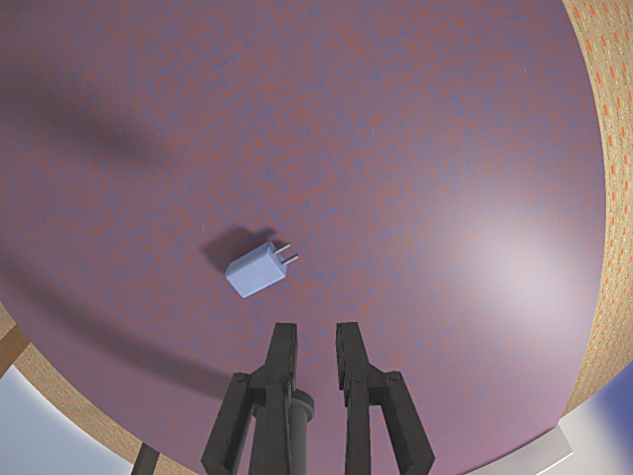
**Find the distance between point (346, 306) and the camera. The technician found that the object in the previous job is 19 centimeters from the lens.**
27.8 centimeters

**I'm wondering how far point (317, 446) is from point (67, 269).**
49.3 centimeters

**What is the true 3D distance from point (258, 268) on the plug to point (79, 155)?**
22.1 centimeters

